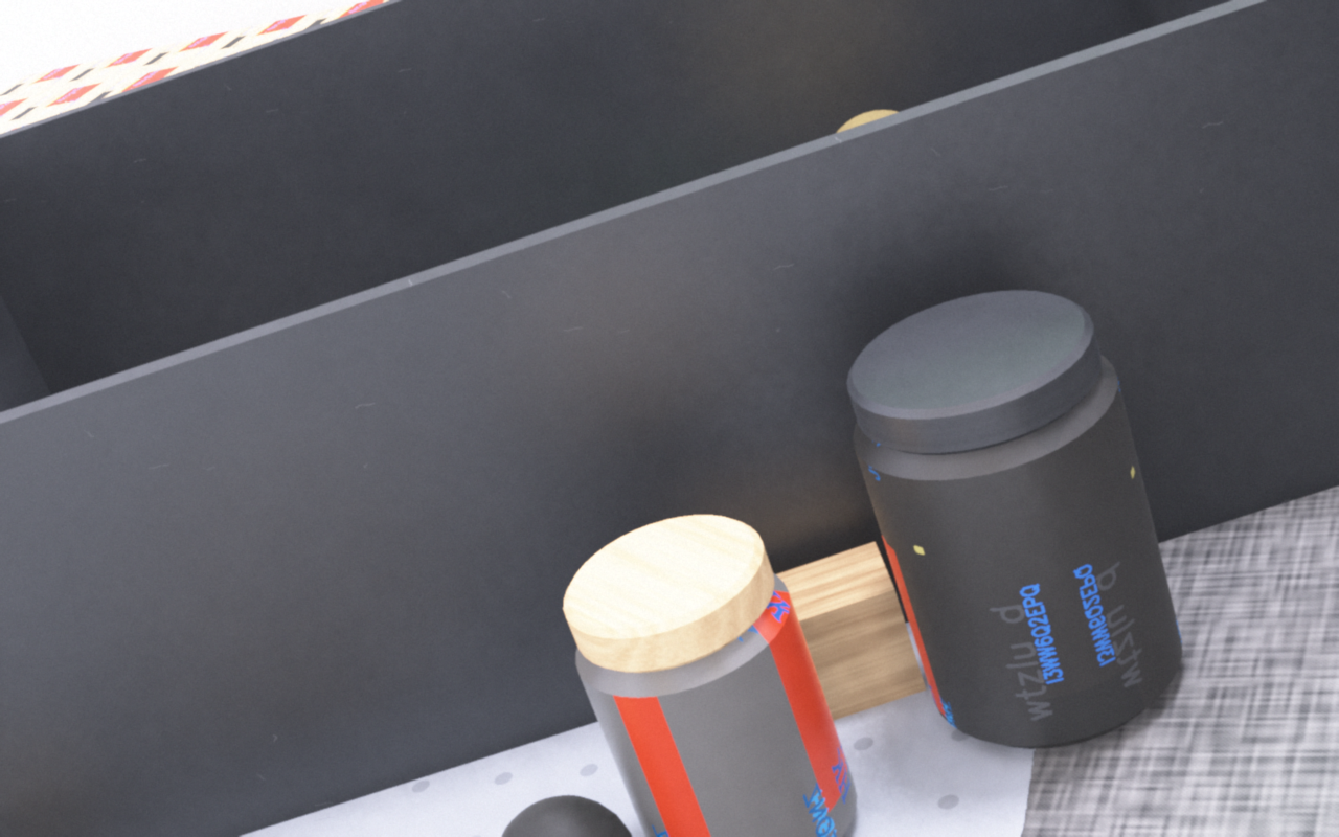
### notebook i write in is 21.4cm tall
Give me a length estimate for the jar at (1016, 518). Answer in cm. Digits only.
13.4

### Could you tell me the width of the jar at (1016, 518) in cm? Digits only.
7.5

